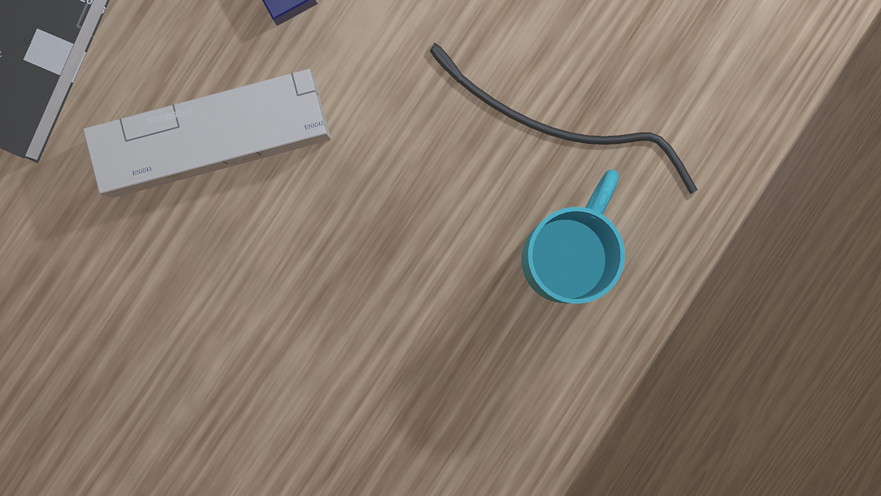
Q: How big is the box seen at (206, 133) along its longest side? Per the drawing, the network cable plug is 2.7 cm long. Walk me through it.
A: Depth ≈ 91.8 cm
Edges: (92, 164), (321, 103)
Span in pixels = √((321 − 92)² + (164 − 103)²) = 237 px
Focal length ≈ 1250 px
Physical span = depth × span in pixels / focal length = 91.8 × 237 / 1250 = 17.4 cm
